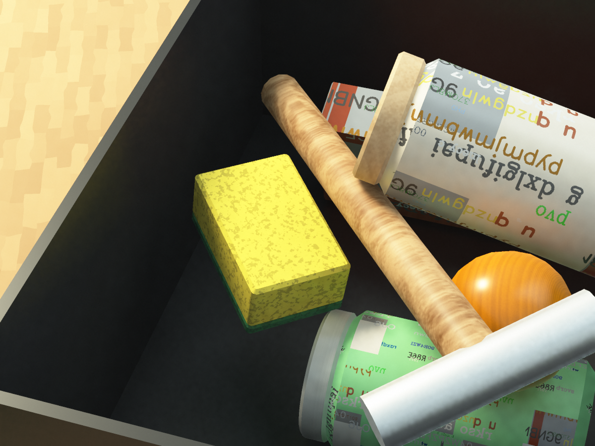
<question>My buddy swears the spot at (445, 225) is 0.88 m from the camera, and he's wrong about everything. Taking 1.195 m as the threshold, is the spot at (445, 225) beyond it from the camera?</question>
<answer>no</answer>
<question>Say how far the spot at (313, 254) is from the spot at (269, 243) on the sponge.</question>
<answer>A string stretched from the spot at (269, 243) on the sponge to the spot at (313, 254) would measure 0.024 m.</answer>
